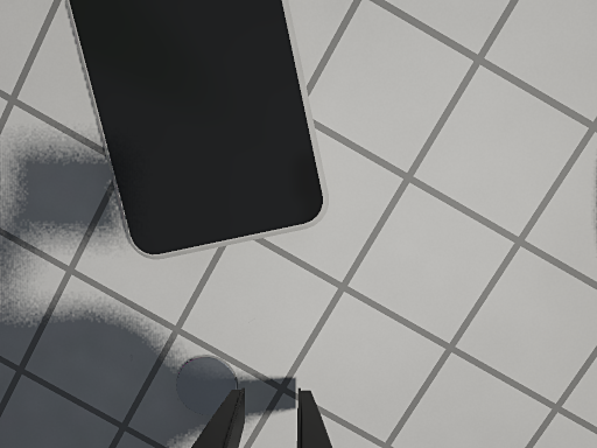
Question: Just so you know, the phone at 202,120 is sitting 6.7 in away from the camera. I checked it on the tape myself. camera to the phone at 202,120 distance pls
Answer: Based on your figure, 6.7 in.

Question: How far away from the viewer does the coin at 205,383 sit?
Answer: 7.6 in from the camera.

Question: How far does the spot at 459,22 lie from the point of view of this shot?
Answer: Depth: 6.8 in.

